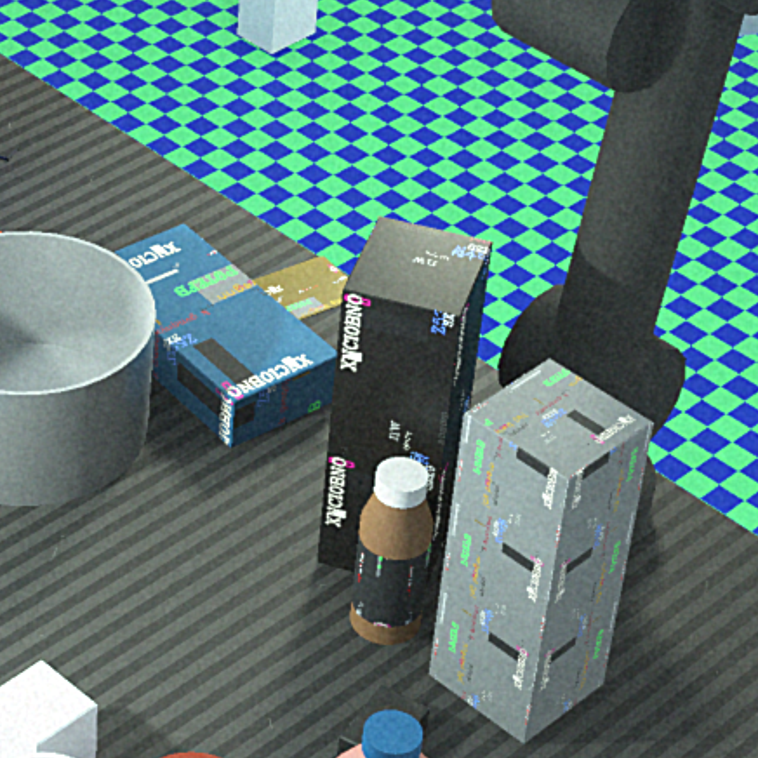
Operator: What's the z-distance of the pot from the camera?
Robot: Estimated at 1.79 m.
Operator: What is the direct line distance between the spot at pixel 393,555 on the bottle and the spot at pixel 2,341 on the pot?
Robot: Around 0.37 m.
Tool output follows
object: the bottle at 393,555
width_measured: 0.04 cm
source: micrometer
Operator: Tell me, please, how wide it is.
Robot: 0.04 cm can't be right. It looks like about 0.04 m.
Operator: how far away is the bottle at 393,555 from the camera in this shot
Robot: I'd say 1.52 m.
